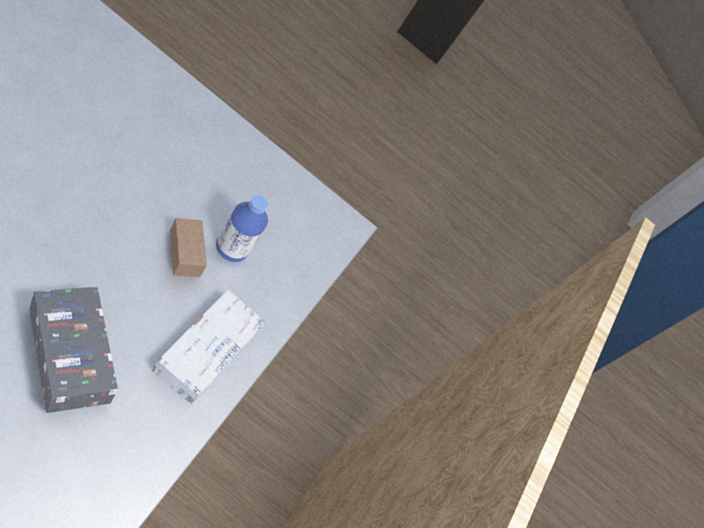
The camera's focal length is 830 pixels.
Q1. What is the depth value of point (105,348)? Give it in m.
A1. 1.27 m.

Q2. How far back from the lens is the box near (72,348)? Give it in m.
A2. 1.24 m.

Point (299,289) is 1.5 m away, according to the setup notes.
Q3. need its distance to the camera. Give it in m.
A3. 1.5 m.

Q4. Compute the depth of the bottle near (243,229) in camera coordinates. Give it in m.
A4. 1.39 m.

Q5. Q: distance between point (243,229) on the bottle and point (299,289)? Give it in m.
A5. 0.18 m.

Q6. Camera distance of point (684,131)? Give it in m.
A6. 4.02 m.

